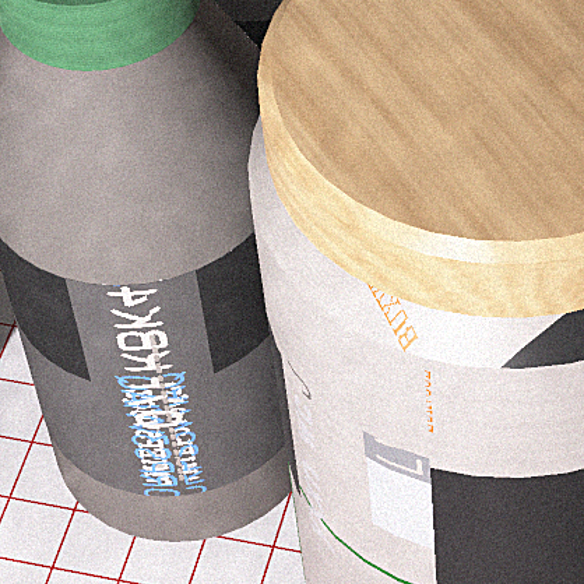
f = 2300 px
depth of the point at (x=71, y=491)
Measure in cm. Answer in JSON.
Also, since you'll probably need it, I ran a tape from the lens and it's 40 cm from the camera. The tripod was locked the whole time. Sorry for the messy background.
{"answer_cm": 40}
